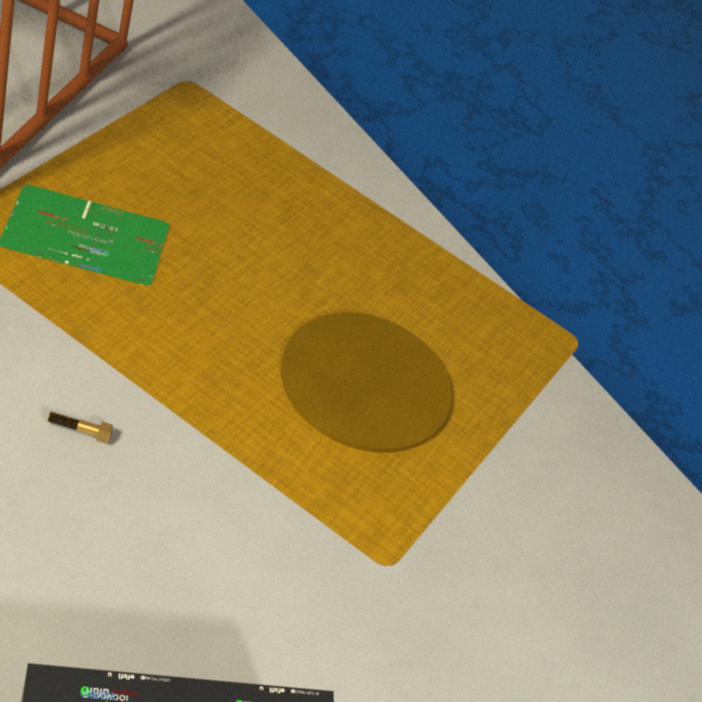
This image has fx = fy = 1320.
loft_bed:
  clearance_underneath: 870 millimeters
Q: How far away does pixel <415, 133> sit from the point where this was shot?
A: ~2188 millimeters
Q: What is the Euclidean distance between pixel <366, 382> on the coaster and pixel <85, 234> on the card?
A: ~180 millimeters
